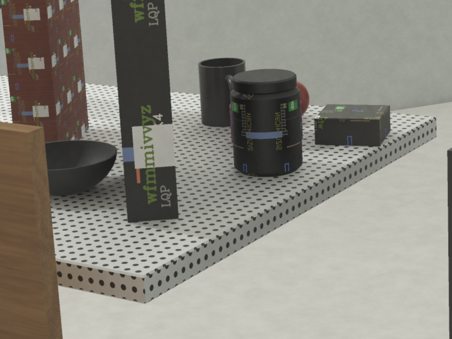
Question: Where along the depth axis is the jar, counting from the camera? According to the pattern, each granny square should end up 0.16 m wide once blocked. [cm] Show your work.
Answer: Physical size ≈ 13.0 cm
Endpoints: (263, 69), (269, 176)
Size in pixels = √((269 − 263)² + (176 − 69)²) = 107 px
Focal length ≈ 1340 px
Depth = focal length × physical size ÷ size in pixels = 1340 × 13.0 ÷ 107 = 162.8 cm
